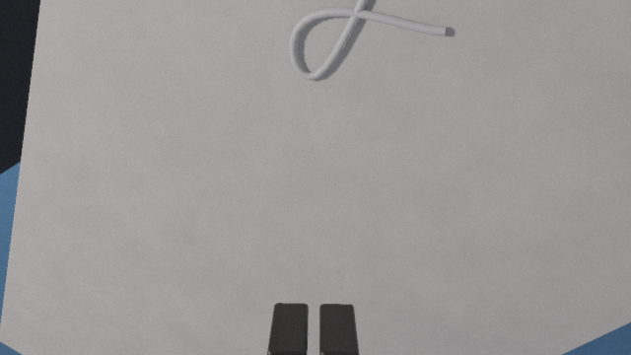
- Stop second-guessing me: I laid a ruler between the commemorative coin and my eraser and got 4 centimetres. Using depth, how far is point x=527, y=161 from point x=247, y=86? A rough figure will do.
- 22 centimetres.
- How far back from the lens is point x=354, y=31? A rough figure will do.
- 31 centimetres.
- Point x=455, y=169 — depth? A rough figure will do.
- 35 centimetres.
